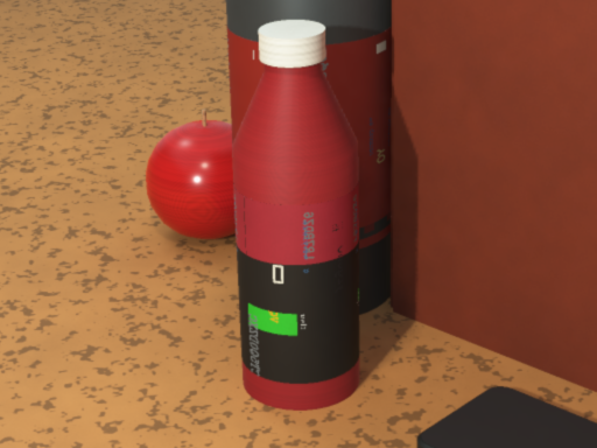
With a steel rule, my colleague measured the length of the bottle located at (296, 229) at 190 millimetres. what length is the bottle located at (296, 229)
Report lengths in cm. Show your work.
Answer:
Real size ≈ 19.0 cm (given)
So the length is 19.0 cm.
